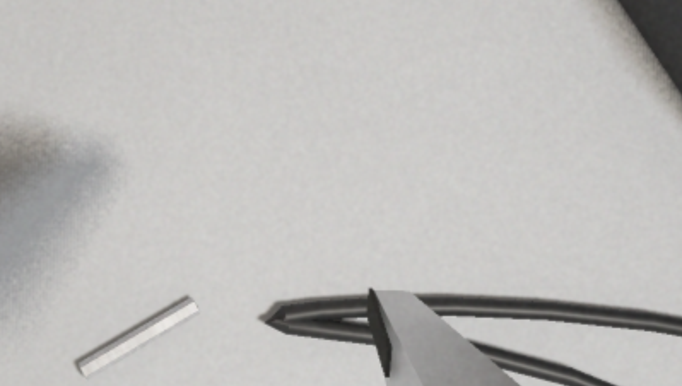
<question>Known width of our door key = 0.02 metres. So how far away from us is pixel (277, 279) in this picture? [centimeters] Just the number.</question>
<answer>21.8</answer>
